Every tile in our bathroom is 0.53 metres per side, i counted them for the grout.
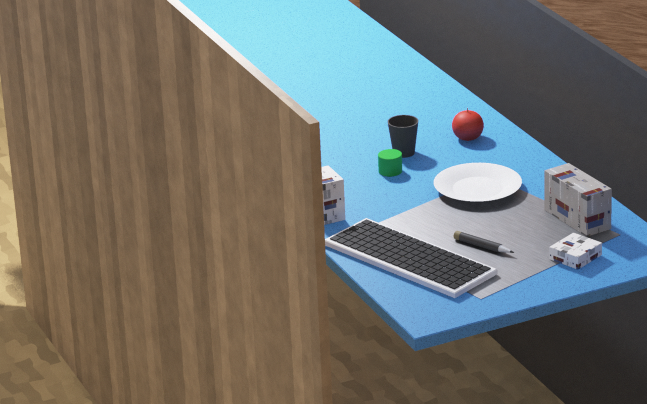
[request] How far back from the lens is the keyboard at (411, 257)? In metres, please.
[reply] Approx. 4.74 metres.
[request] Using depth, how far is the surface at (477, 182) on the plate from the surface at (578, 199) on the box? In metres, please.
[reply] Approx. 0.32 metres.
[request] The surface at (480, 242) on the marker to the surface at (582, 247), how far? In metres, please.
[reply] Approx. 0.21 metres.
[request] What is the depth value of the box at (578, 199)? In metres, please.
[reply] Approx. 4.82 metres.
